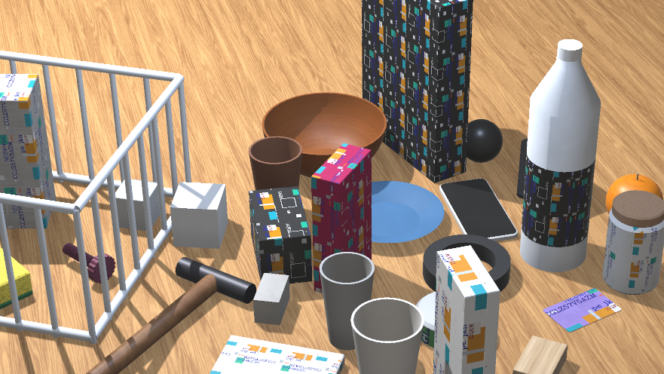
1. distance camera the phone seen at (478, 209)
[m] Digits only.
1.98
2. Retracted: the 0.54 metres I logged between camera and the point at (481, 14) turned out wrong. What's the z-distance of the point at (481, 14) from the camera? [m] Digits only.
2.51
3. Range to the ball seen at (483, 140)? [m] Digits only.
2.05
